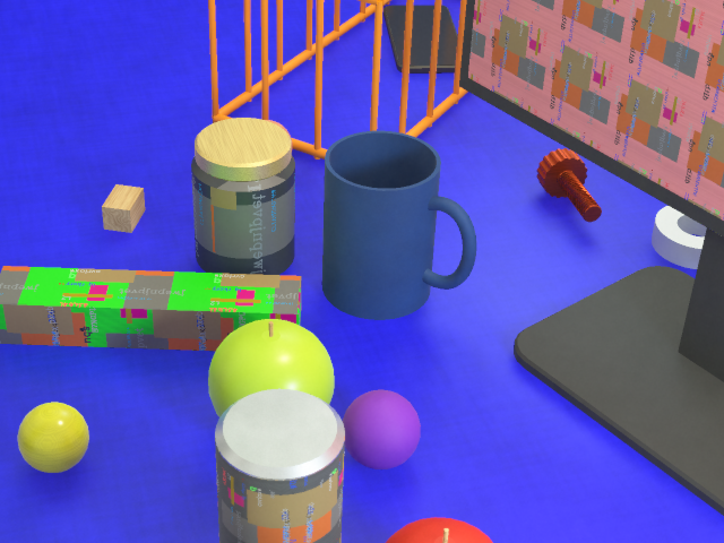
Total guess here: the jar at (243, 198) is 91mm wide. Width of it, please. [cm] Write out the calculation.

Distance from the camera ≈ 92.0 cm
Edges: (192, 196), (294, 196)
Apparent span = 294 - 192 = 102 px
Focal length ≈ 1280 px
Physical span = distance from the camera × apparent span / focal length = 92.0 × 102 / 1280 = 7.3 cm
